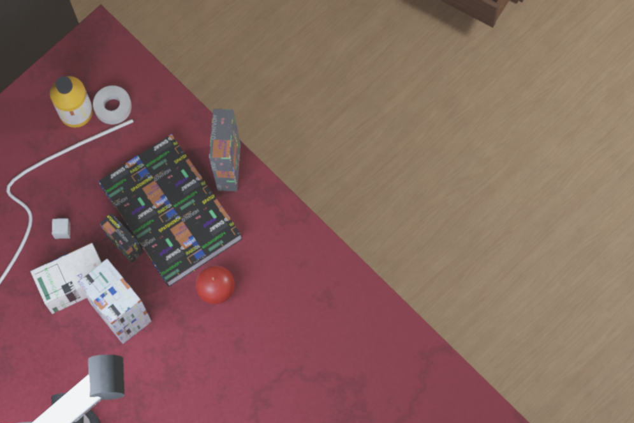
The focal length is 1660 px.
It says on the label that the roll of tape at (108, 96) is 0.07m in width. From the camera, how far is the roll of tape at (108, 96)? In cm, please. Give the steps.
Actual size = 7.0 cm, as given
Edges: (95, 112), (129, 97)
Apparent size = sqrt((129 - 95)**2 + (112 - 97)**2) = 37 px
Depth = focal length * actual size / apparent size = 1660 * 7.0 / 37 = 314.1 cm
